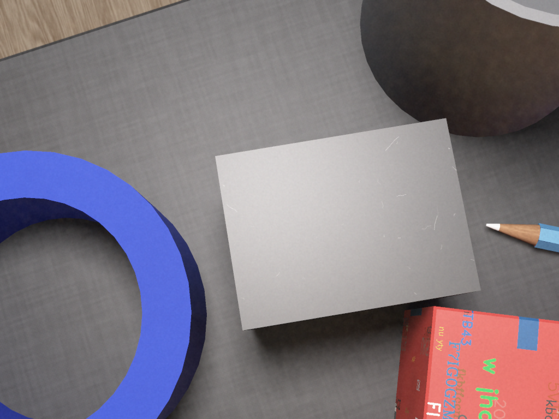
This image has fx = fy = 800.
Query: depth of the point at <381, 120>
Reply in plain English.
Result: Seen from the camera, the point at <381, 120> lies at a depth of 30.8 cm.
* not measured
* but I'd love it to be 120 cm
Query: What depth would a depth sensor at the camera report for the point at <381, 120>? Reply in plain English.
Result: The depth of the point at <381, 120> is 30.8 cm.
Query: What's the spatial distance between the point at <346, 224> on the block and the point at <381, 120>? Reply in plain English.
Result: The distance from the point at <346, 224> on the block to the point at <381, 120> is 8.3 cm.
